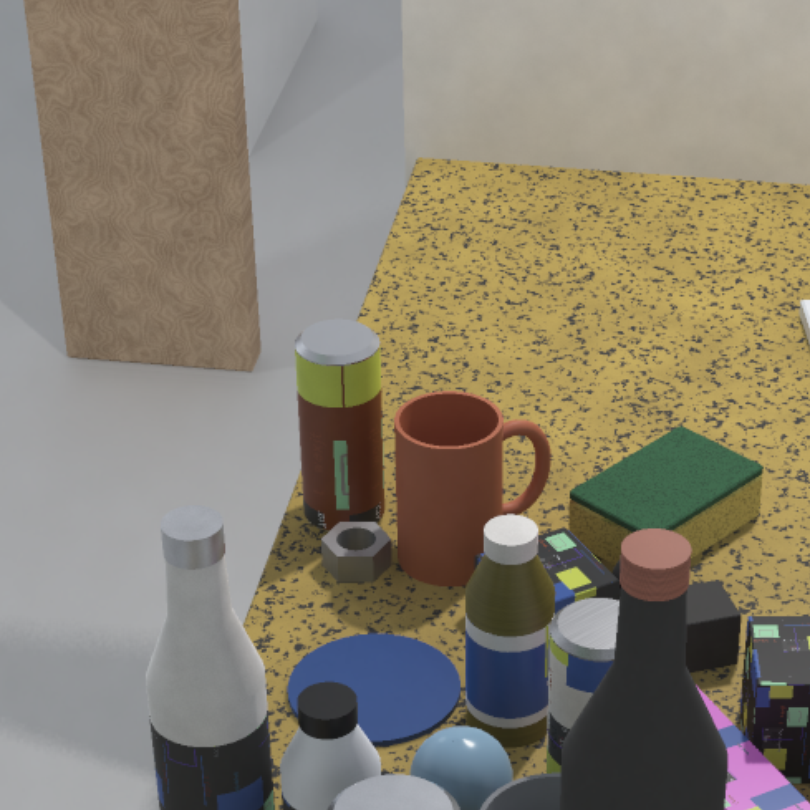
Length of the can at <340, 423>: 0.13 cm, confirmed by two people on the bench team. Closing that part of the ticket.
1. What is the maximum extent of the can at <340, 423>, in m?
That 0.13 cm doesn't fit this picture. I'd estimate 0.13 m.
